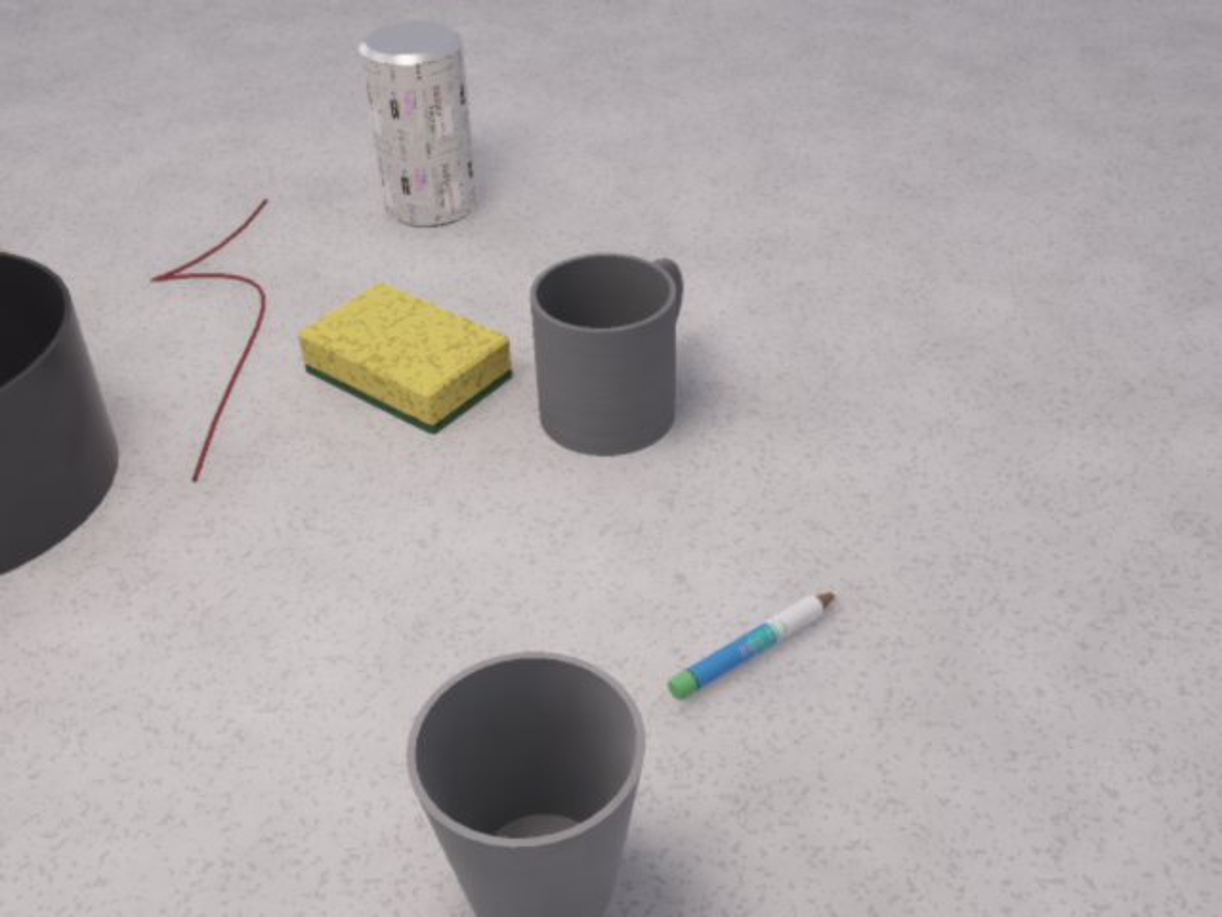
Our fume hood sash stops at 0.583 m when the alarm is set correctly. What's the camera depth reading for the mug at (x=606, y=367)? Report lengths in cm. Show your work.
Physical size ~ 7.2 cm
Edges: (535, 354), (674, 354)
Size in pixels = 674 - 535 = 139 px
Focal length ~ 1260 px
Distance = focal length * physical size / size in pixels = 1260 * 7.2 / 139 = 65.3 cm
